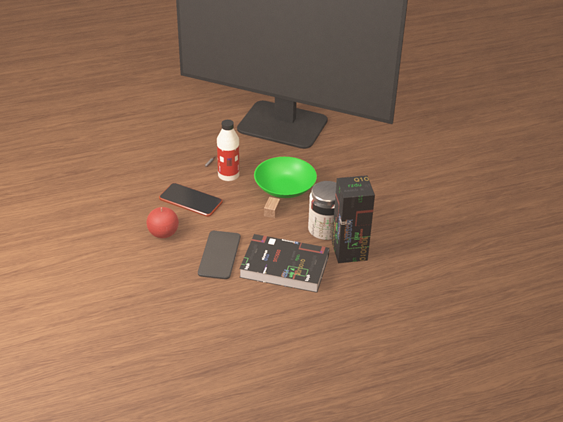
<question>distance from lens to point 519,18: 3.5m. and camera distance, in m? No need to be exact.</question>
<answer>3.5</answer>
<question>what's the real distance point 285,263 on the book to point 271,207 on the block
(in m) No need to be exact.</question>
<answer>0.2</answer>
